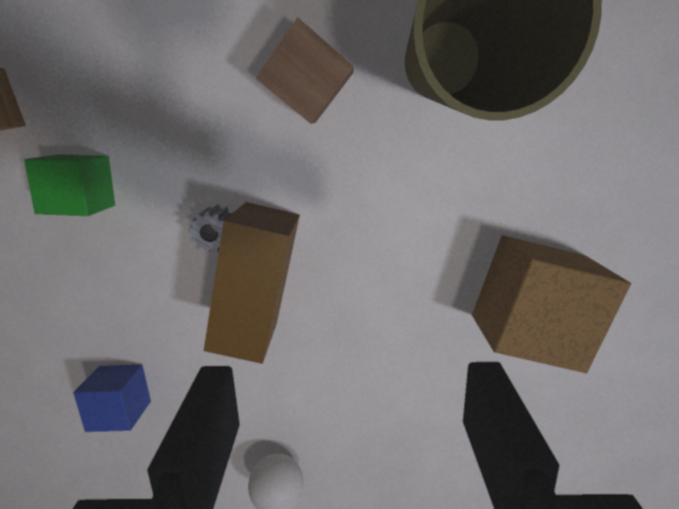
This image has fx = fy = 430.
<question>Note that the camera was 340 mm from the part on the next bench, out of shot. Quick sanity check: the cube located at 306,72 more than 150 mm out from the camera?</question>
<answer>Yes.</answer>
